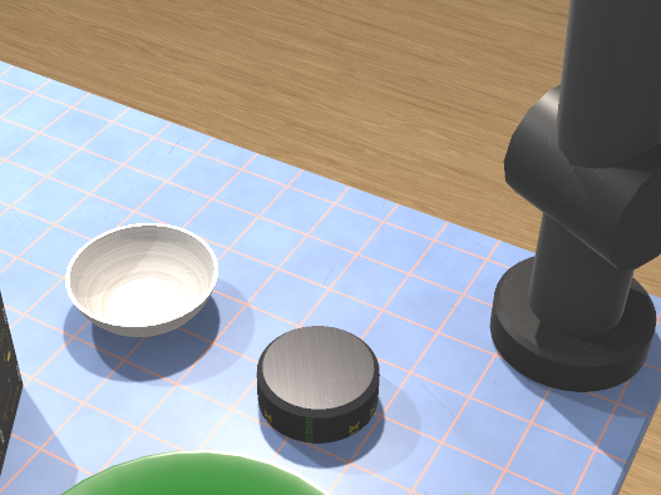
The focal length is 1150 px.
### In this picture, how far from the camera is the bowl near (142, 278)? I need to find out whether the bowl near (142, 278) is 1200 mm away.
899 mm

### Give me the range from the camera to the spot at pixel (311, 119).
2601 mm

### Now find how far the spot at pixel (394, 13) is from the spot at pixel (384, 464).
2309 mm

